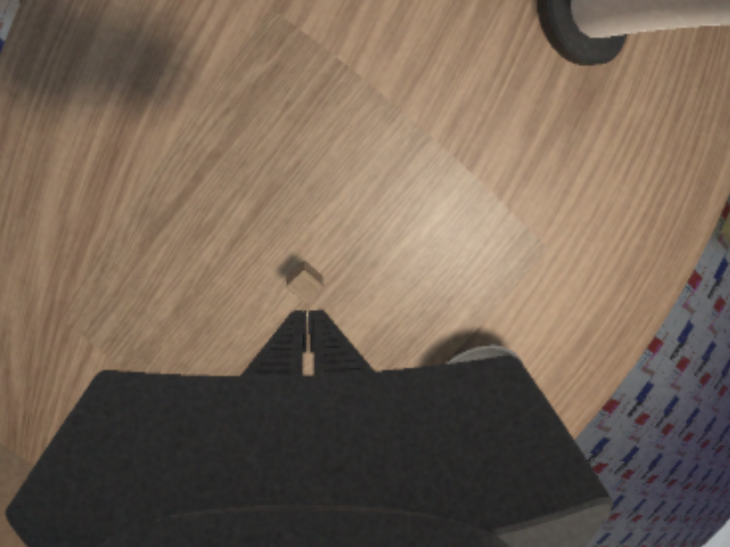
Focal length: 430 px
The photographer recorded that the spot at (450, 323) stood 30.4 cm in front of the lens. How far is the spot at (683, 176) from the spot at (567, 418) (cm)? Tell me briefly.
I get 23 cm.
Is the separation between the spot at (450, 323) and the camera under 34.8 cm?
yes
